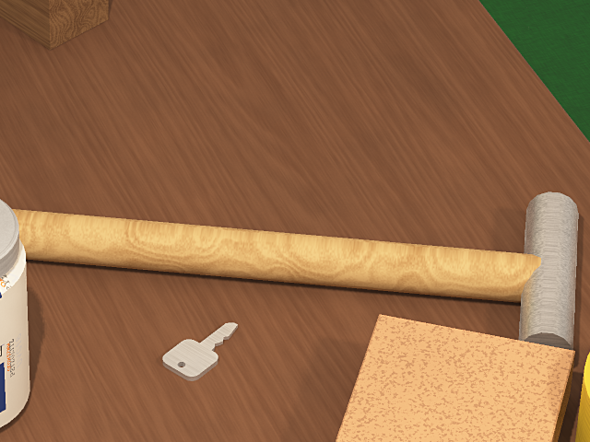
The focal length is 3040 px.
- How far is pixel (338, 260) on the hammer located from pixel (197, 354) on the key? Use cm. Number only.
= 9
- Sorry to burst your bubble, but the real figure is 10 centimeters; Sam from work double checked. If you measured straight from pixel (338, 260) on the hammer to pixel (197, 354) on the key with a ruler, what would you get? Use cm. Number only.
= 10
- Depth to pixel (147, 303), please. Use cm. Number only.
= 173
